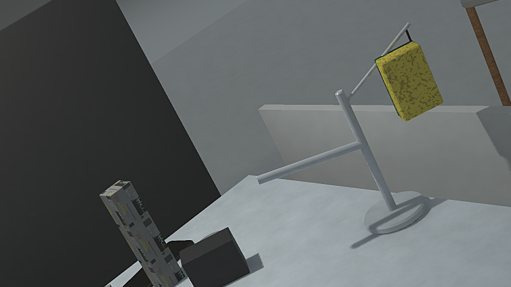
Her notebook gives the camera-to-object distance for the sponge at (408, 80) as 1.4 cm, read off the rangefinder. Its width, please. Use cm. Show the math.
1.4 cm can't be right, so I'll go by the picture.
Depth ≈ 136.8 cm
Endpoints: (387, 90), (430, 71)
Size in pixels = √((430 - 387)² + (90 - 71)²) = 47 px
Focal length ≈ 920 px
Physical size = depth × size in pixels / focal length = 136.8 × 47 / 920 = 7.0 cm
